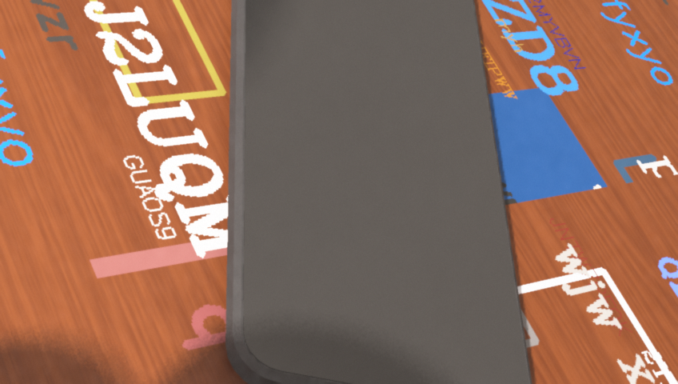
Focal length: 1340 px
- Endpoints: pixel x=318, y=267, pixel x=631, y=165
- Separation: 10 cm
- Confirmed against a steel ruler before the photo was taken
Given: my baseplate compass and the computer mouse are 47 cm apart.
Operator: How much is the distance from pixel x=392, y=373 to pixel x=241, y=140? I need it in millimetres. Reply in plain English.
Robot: From pixel x=392, y=373 to pixel x=241, y=140 it is 56 mm.
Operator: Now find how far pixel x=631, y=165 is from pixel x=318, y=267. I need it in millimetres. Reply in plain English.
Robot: The direct distance between pixel x=318, y=267 and pixel x=631, y=165 works out to 100 mm.
